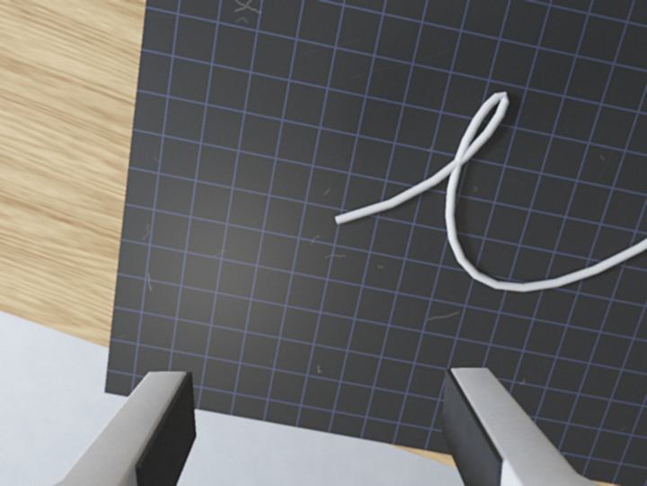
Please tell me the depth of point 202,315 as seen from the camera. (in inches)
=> 13.5
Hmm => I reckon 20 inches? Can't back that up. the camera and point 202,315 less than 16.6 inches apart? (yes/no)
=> yes
